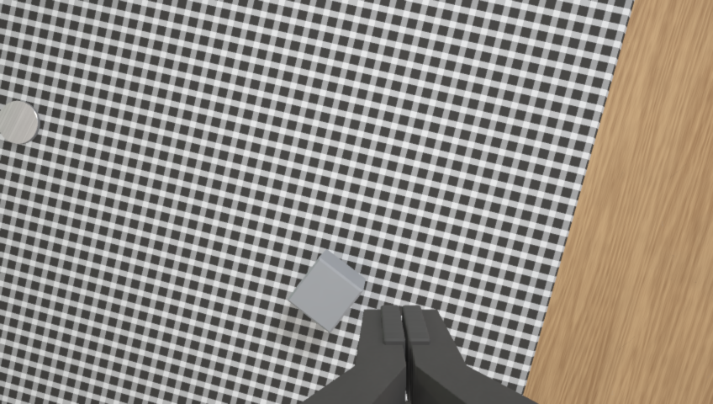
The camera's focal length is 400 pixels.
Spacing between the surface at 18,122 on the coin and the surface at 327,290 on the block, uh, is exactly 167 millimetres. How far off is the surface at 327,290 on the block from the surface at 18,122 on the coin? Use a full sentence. Going straight from the surface at 18,122 on the coin to the surface at 327,290 on the block covers 167 millimetres.
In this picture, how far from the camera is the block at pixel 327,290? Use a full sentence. The z-distance from the camera to the block at pixel 327,290 is 159 millimetres.
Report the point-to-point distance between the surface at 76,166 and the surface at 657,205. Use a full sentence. Measured in 3D, the distance from the surface at 76,166 to the surface at 657,205 is 745 millimetres.
